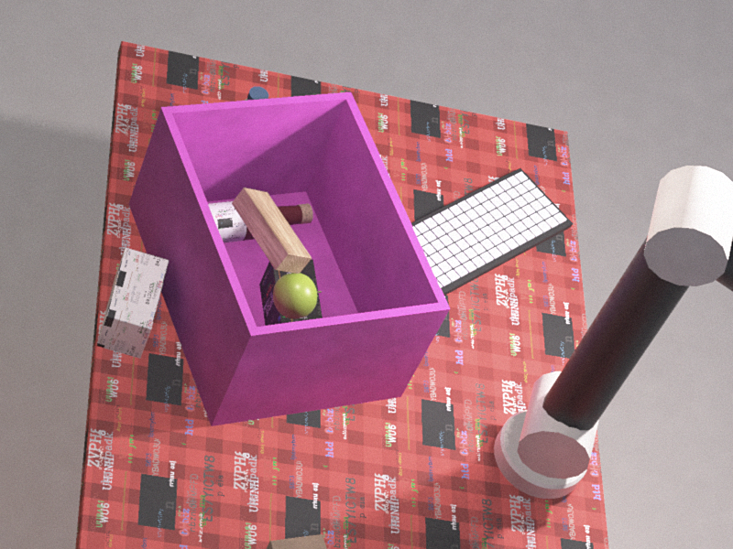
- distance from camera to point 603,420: 4.22 meters
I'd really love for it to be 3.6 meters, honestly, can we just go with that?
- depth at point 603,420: 4.22 meters
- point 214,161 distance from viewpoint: 3.07 meters
